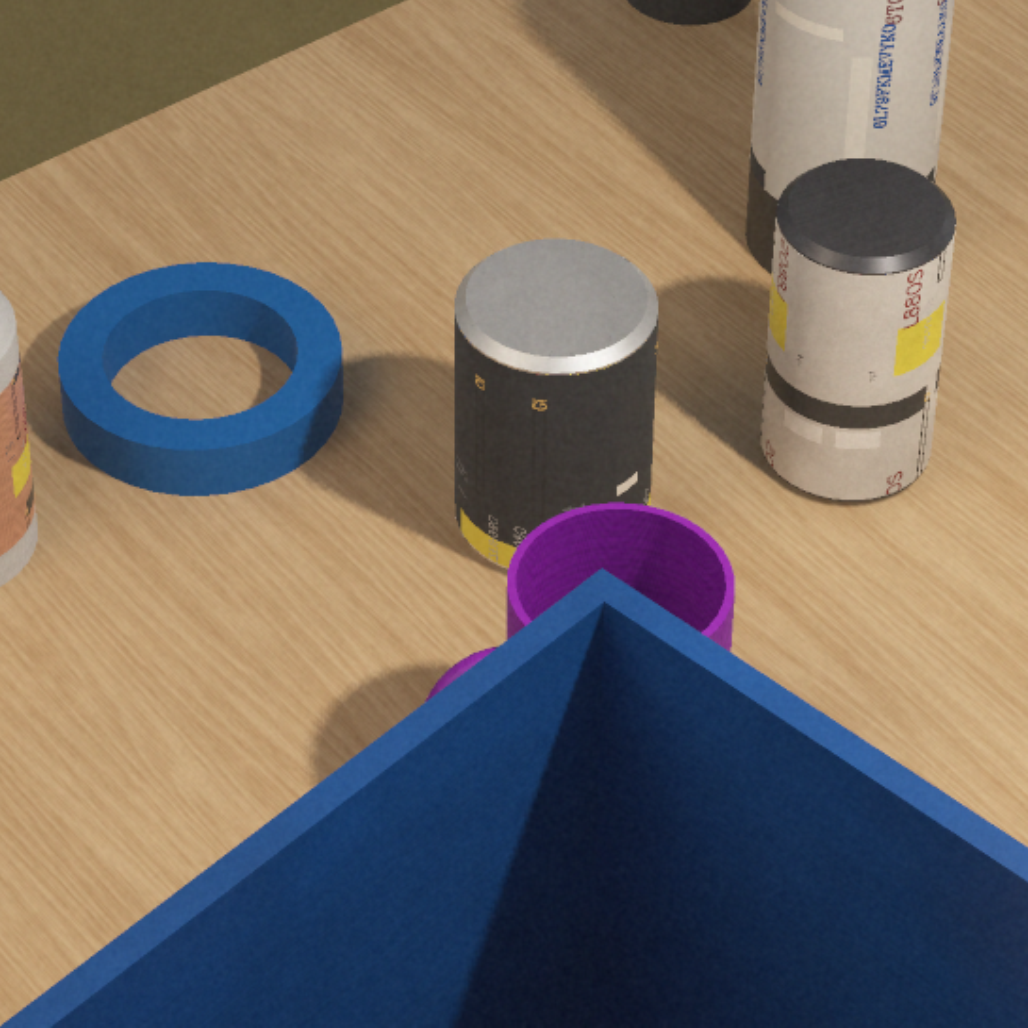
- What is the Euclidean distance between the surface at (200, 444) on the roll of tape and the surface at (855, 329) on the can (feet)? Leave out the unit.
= 0.8
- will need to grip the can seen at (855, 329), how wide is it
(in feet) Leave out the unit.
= 0.2
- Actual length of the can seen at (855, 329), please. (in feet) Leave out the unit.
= 0.4
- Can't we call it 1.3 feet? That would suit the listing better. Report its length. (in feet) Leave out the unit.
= 0.4
